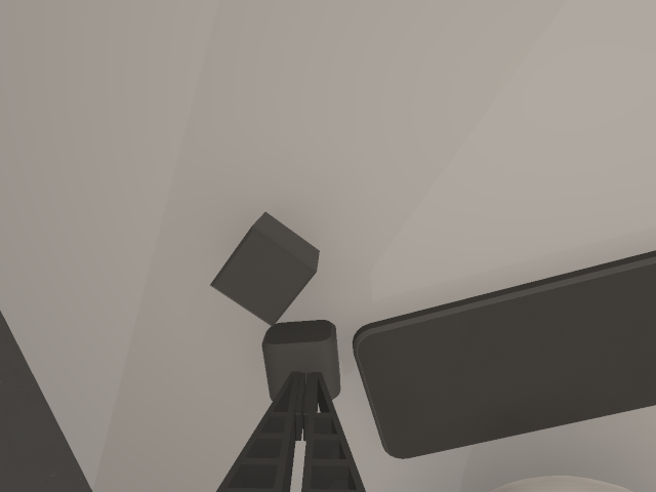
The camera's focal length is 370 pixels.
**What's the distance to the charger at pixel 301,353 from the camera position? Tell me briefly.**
0.149 metres.

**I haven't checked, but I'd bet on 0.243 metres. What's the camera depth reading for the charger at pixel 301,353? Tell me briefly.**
0.149 metres.

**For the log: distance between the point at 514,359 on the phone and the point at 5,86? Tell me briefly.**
Around 0.238 metres, point to point.

